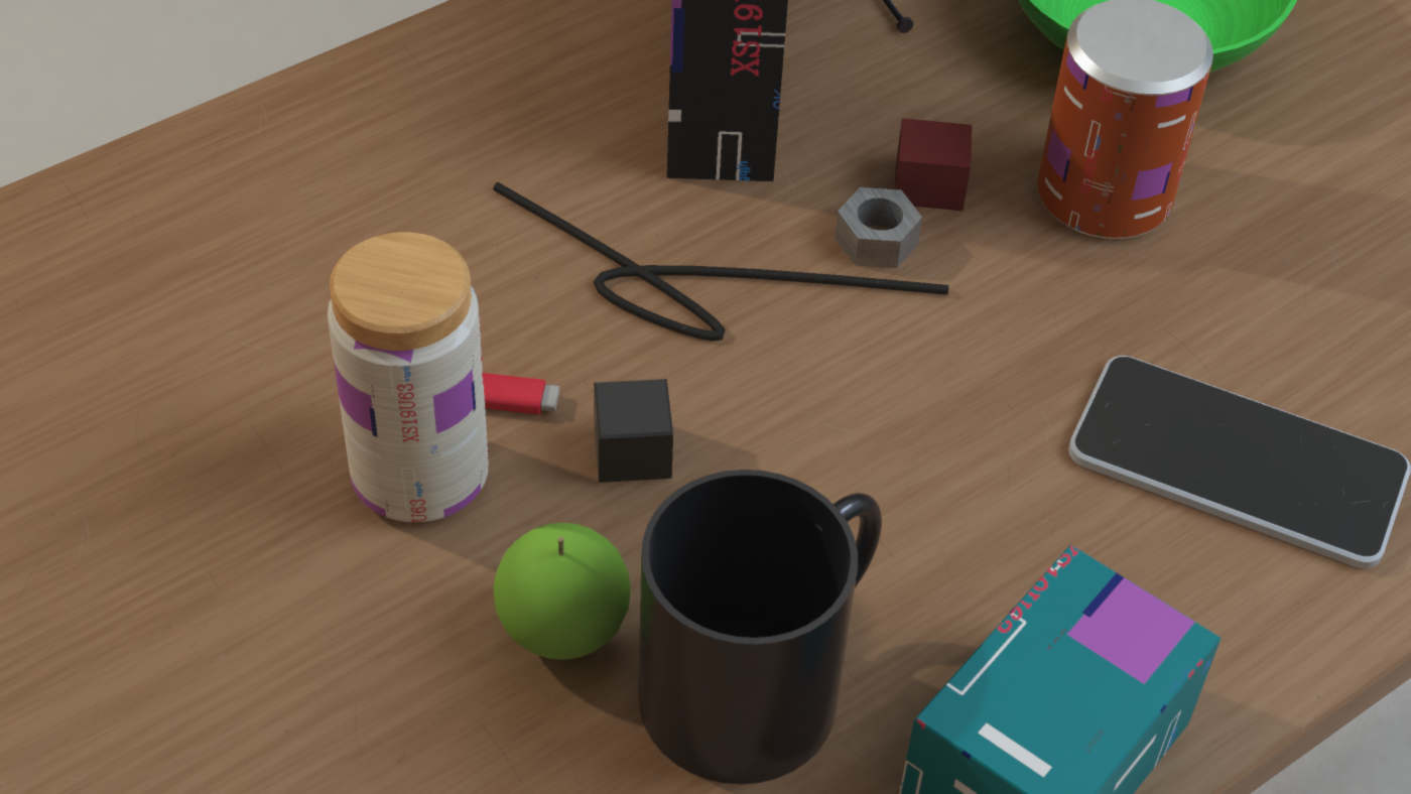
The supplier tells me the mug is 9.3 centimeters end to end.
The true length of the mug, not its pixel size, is 9.3 centimeters.
